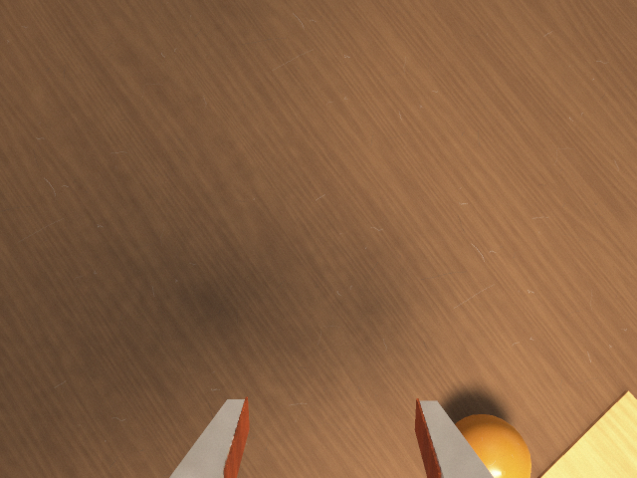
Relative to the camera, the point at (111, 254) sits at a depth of 0.255 m.
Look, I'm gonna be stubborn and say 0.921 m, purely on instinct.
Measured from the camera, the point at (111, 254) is 0.255 m away.
